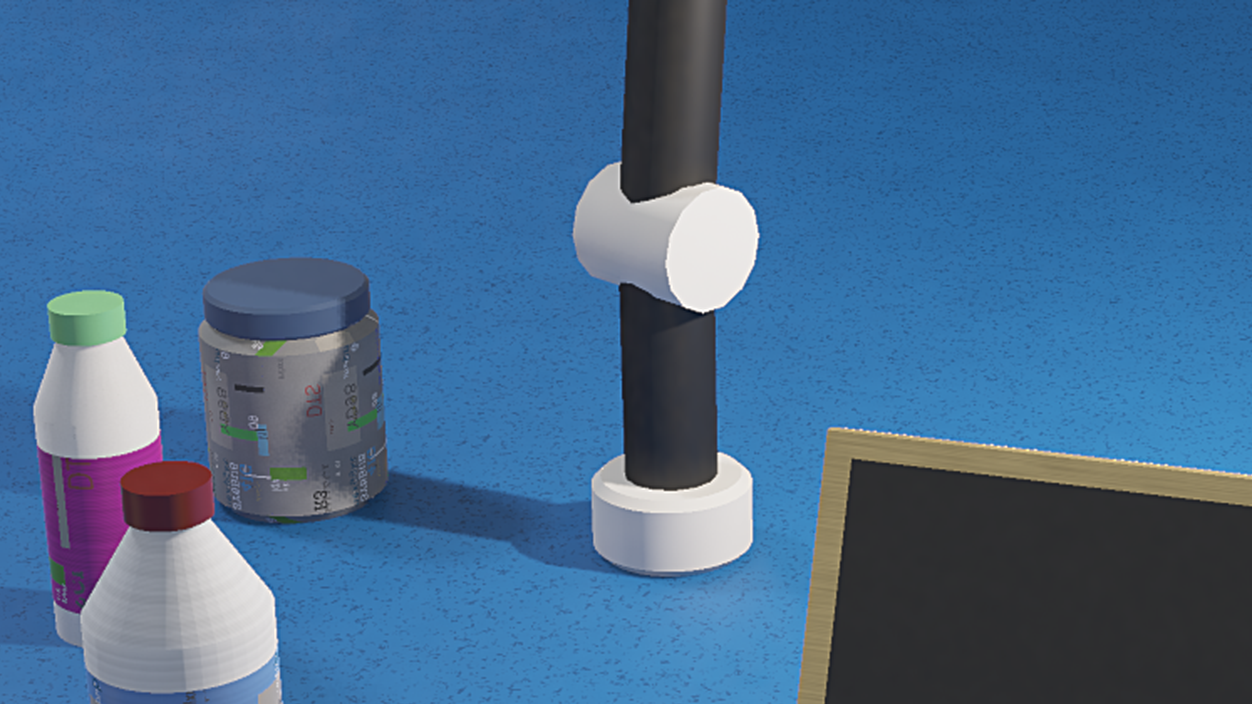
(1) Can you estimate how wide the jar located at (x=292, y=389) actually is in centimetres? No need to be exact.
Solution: Approximately 8 centimetres
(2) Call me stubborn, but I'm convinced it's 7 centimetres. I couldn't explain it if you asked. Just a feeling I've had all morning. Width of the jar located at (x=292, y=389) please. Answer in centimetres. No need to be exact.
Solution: Approximately 8 centimetres
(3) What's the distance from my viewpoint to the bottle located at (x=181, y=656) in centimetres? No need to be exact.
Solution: Approximately 100 centimetres
